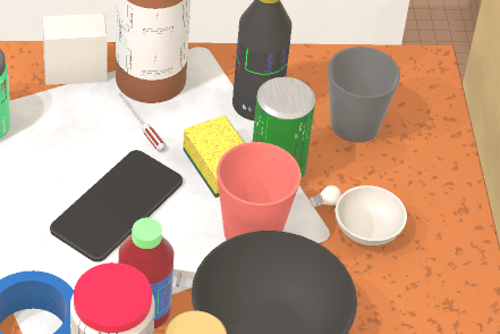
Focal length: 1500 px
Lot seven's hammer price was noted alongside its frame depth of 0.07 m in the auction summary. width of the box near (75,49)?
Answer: 0.08 m.
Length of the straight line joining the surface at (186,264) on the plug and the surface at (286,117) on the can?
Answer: 0.19 m.
